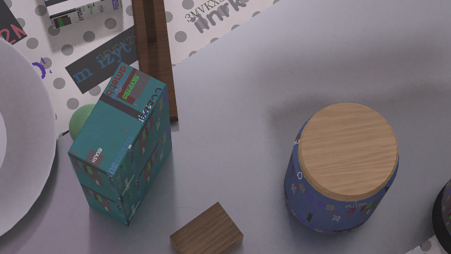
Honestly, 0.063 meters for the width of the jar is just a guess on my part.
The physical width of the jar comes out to 0.084 meters.
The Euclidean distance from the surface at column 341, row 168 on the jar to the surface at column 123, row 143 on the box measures 0.176 meters.
